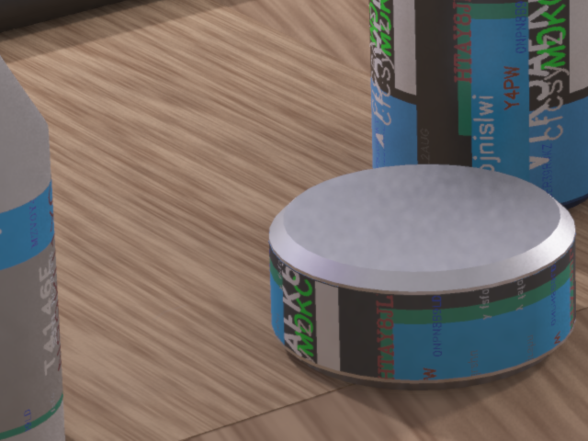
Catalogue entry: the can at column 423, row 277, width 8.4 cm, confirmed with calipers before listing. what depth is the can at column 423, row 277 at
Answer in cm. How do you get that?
Physical span = 8.4 cm (from the question)
Endpoints: (270, 277), (575, 277)
Apparent span = 575 - 270 = 305 px
Focal length: about 3810 px
Distance = focal length * physical span / apparent span = 3810 * 8.4 / 305 = 104.9 cm
